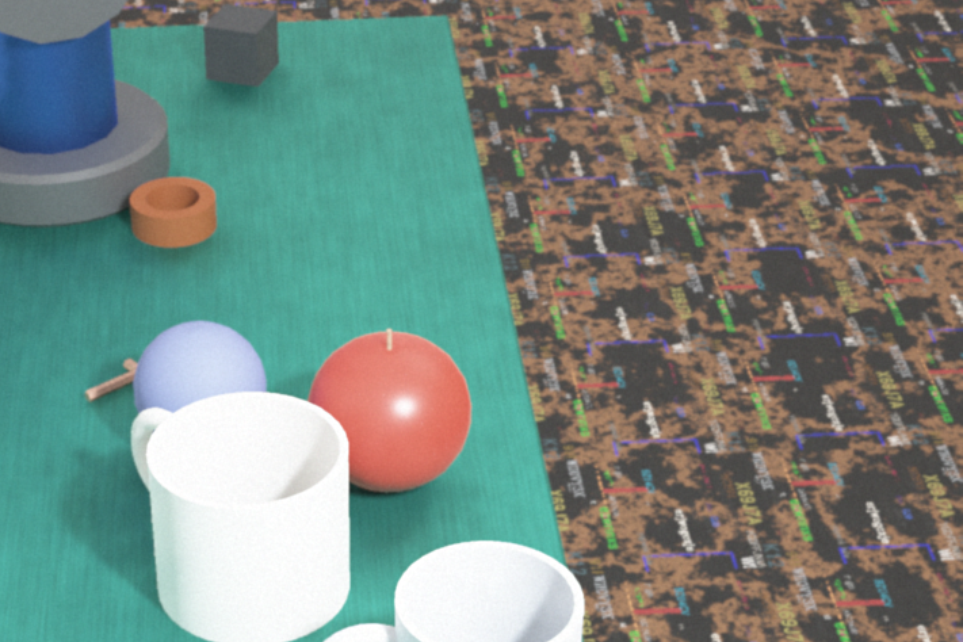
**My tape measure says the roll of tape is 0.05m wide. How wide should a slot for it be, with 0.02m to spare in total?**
0.07m

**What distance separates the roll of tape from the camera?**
1.27m

